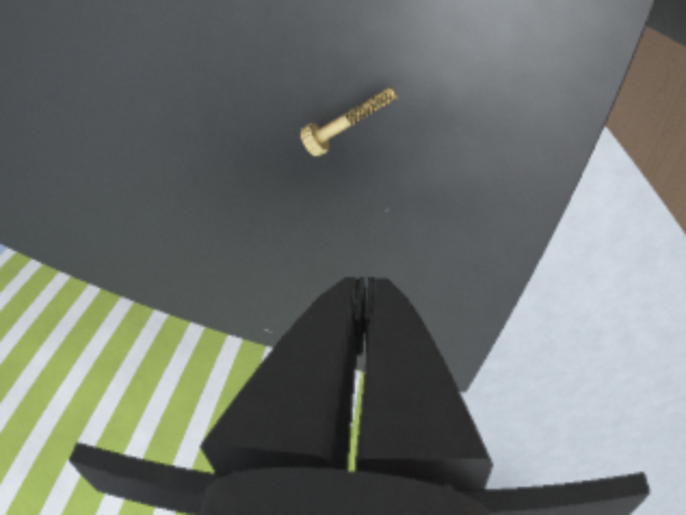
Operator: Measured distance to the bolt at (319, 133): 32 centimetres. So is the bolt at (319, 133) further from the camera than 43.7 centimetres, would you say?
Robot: no
